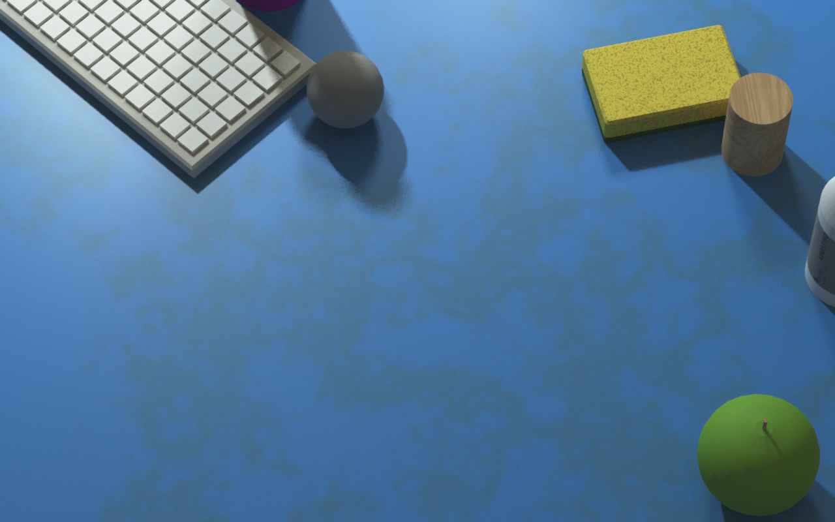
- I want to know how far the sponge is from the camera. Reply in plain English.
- The sponge sits about 5.6 feet away.
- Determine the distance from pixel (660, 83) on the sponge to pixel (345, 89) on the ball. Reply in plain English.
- Around 0.8 feet, point to point.
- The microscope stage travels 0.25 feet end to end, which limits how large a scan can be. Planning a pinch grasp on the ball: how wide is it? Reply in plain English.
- Close to 0.2 feet.
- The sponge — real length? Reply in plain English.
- close to 0.4 feet
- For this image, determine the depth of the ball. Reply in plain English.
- Looks like 5.5 feet.
